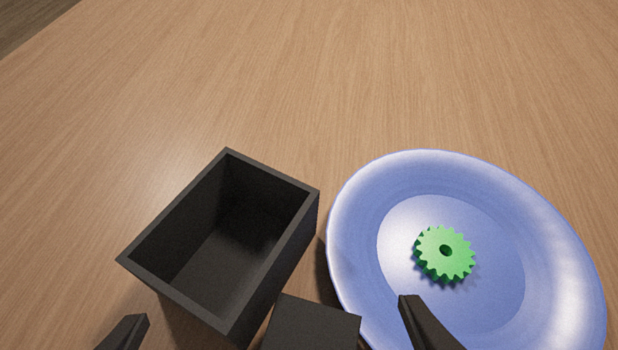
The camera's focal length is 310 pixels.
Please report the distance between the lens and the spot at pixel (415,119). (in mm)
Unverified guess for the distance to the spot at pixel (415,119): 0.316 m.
392 mm
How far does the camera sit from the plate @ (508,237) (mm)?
292 mm
